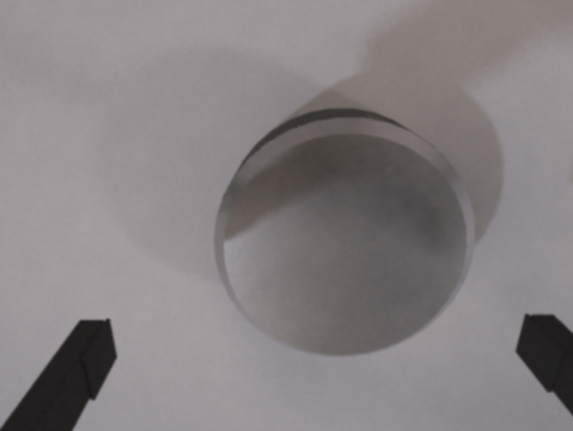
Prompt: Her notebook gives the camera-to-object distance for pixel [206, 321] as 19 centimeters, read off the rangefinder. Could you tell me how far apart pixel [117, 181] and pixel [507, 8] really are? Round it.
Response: 15 centimeters

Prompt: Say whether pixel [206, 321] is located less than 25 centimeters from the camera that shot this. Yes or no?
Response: Yes

